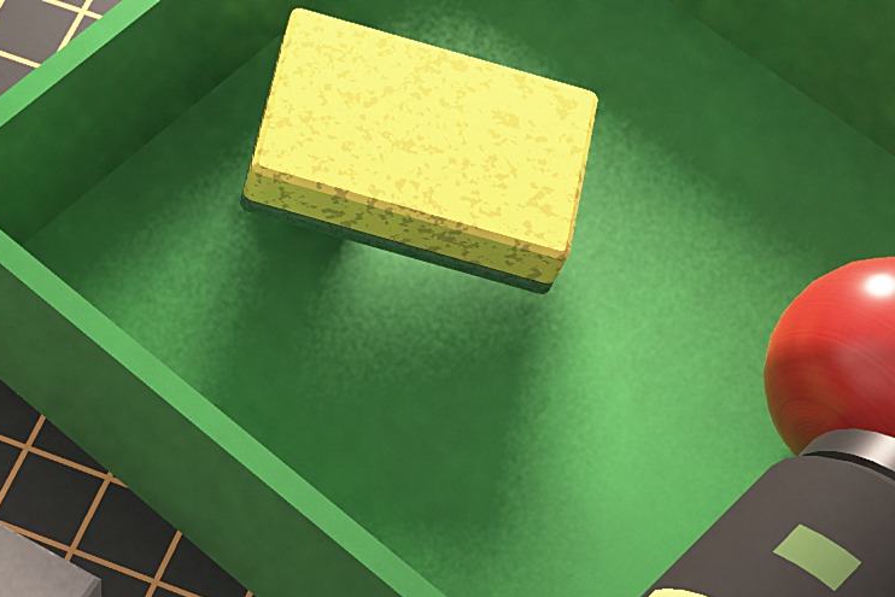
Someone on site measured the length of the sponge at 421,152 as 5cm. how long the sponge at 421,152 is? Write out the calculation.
Real span = 5.0 cm (as stated)
No estimate is needed, so the answer is 5.0 cm.
